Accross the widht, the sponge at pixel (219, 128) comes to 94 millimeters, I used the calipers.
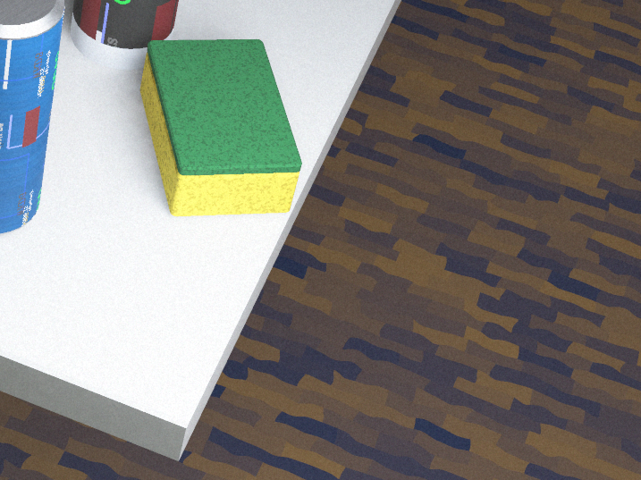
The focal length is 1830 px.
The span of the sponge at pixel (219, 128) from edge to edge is 94 millimeters.
